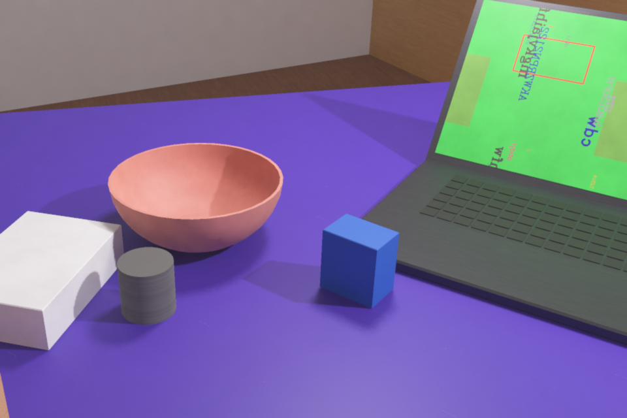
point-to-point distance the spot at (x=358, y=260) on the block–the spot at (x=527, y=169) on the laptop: 32.2 centimetres
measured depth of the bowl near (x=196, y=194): 81.6 centimetres
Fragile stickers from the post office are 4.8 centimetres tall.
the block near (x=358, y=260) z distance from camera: 65.5 centimetres
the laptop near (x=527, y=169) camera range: 88 centimetres
